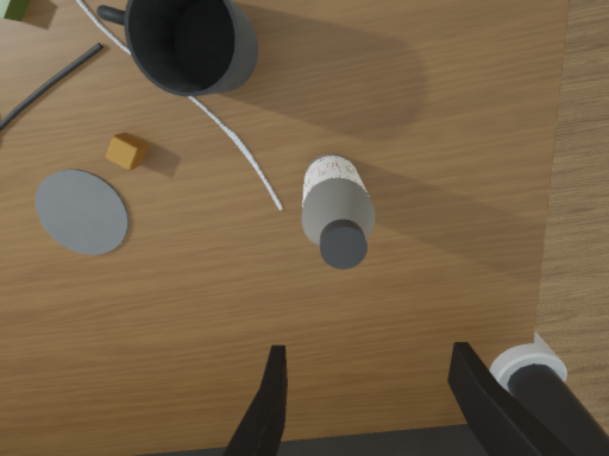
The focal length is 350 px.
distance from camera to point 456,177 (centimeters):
37.3
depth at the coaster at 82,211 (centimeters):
39.3
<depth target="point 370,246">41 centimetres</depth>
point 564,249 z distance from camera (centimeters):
119
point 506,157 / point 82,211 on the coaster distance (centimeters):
46.7
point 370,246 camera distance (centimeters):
41
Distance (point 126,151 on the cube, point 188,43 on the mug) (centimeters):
12
